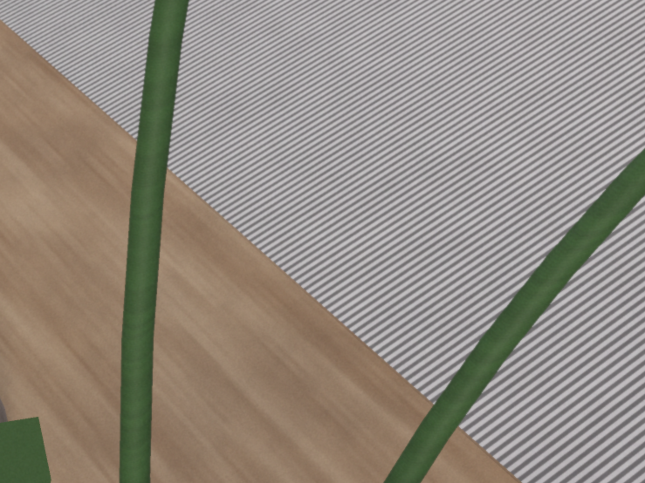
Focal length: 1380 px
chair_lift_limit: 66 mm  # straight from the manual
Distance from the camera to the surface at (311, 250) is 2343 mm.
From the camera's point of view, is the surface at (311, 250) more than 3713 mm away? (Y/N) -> N
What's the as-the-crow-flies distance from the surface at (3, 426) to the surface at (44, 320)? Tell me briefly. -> Straight line: 456 mm.
